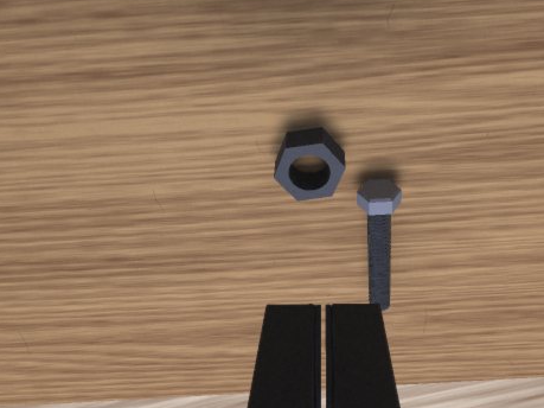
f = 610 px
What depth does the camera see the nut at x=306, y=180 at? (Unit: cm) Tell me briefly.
About 19.4 centimeters from the camera.
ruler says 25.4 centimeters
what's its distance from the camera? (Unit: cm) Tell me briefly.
The depth is 25.4 centimeters.
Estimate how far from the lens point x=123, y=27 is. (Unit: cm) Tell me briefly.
The camera is 22.8 centimeters from point x=123, y=27.
